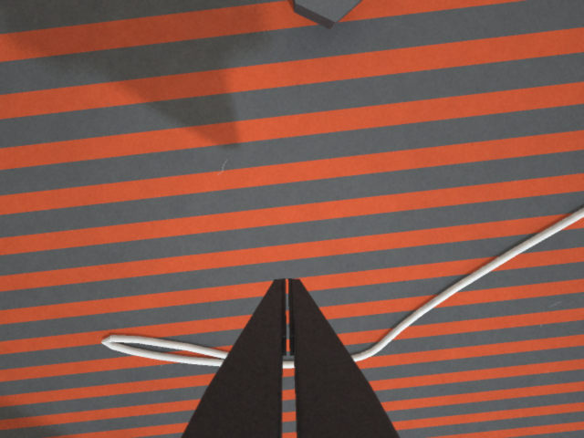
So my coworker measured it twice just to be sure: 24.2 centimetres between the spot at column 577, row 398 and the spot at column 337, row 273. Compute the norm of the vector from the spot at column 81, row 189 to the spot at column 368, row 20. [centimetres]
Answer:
about 17.6 cm
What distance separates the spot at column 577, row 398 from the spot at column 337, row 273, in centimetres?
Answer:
24.2 cm
